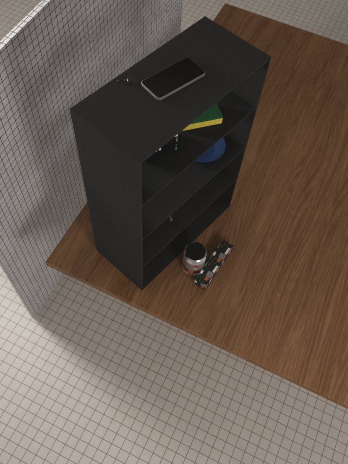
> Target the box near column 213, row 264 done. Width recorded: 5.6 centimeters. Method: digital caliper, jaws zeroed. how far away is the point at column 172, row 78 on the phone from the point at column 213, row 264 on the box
Roughly 84.9 centimeters
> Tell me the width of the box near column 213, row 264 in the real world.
5.6 centimeters
